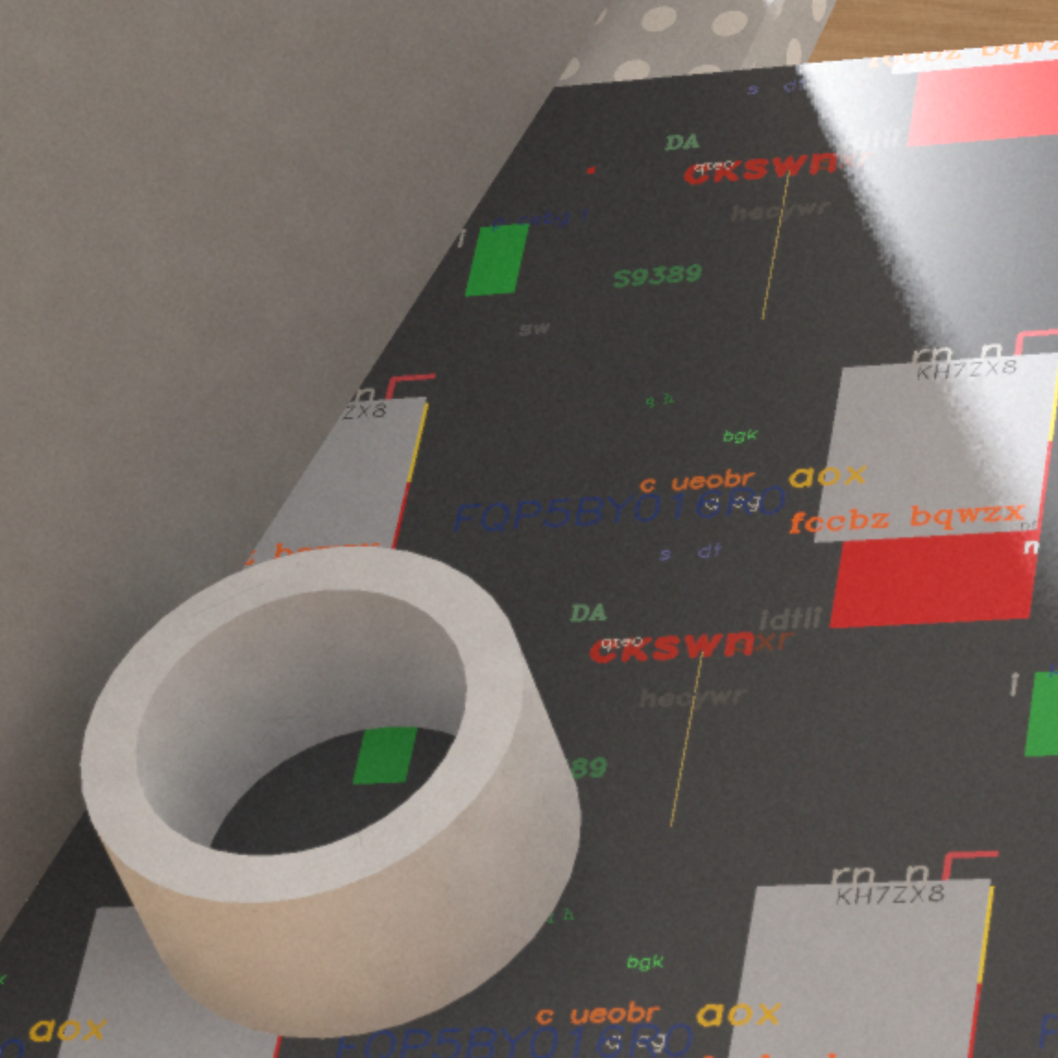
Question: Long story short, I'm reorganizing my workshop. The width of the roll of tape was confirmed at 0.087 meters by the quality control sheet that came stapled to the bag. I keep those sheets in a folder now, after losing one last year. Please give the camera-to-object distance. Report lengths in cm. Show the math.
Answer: Actual span = 8.7 cm, as given
Edges: (122, 879), (544, 706)
Span in pixels = sqrt((544 - 122)^2 + (879 - 706)^2) = 456 px
Focal length: about 5450 px
Depth = focal length * actual span / span in pixels = 5450 * 8.7 / 456 = 104.0 cm
